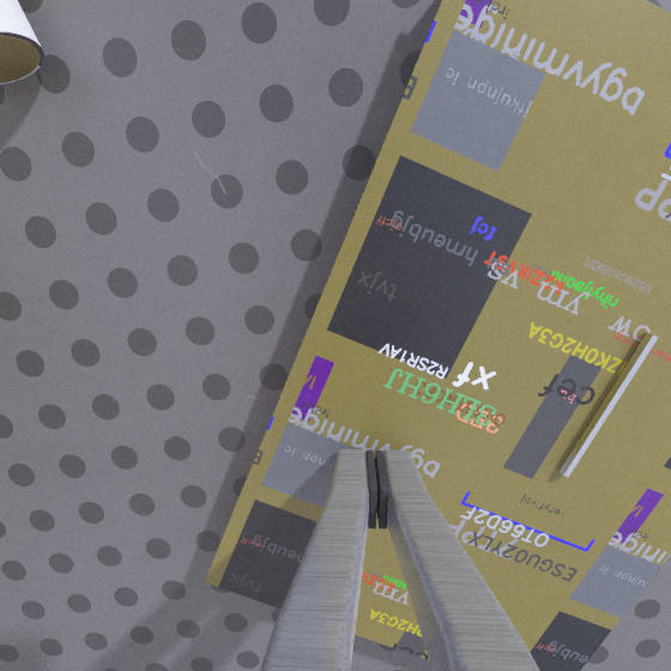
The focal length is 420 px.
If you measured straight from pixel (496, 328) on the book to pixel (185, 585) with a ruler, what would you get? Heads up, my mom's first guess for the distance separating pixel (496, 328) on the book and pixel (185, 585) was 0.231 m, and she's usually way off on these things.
I get 0.165 m.

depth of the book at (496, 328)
0.129 m, roughly.

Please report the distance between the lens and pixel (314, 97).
The camera is 0.128 m from pixel (314, 97).

